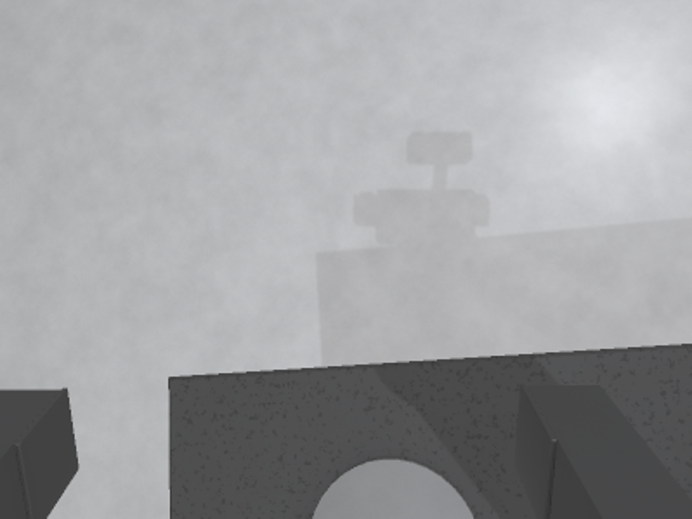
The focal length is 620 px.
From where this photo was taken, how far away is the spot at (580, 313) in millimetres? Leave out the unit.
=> 903
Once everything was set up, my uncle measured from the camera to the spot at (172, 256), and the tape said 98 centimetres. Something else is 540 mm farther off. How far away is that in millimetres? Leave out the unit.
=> 1520
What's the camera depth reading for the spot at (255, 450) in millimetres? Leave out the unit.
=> 315
